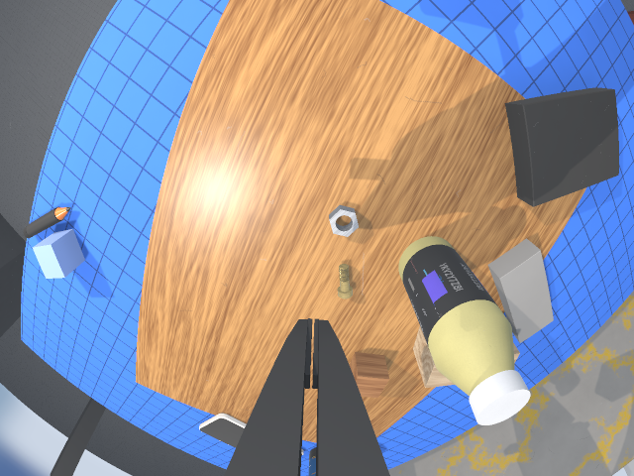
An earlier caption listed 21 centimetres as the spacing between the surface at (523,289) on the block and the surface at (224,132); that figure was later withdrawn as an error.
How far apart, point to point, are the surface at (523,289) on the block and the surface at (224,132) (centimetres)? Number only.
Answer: 27.9
